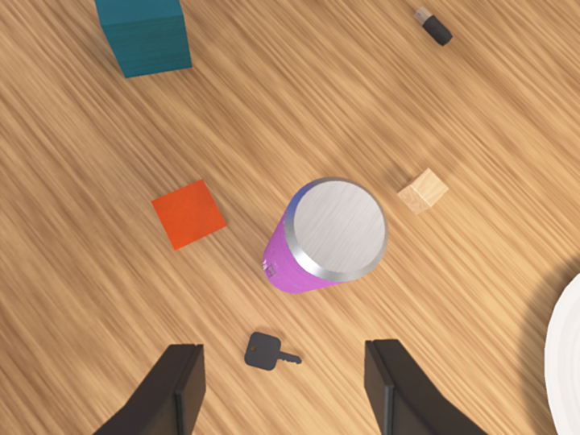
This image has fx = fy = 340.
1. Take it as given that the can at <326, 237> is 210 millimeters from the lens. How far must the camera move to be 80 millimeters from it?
130 millimeters
